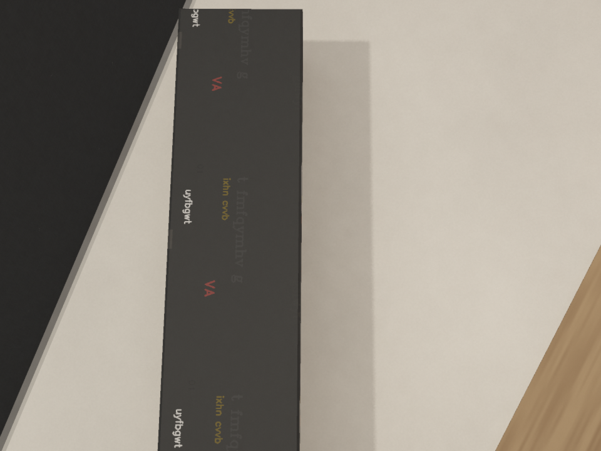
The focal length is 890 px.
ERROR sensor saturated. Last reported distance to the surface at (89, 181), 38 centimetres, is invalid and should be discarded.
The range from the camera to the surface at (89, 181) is 102 centimetres.
